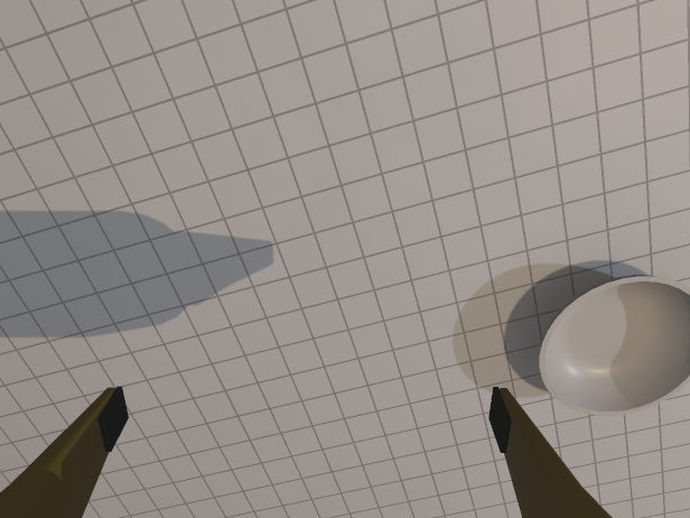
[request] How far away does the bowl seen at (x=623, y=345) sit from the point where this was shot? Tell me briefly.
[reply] Roughly 30.7 centimeters.
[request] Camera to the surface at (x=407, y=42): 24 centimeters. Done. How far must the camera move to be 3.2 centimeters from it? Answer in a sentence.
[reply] That comes to 20.8 centimeters.
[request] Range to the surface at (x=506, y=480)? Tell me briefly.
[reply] 36 centimeters from the camera.
